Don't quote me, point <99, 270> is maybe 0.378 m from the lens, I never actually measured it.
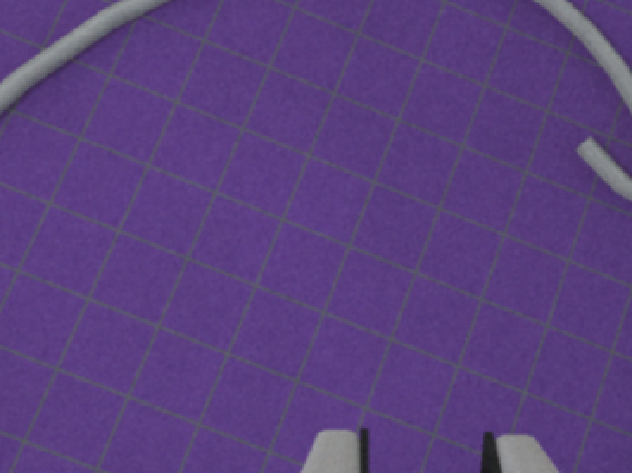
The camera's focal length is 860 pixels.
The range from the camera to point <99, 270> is 0.244 m.
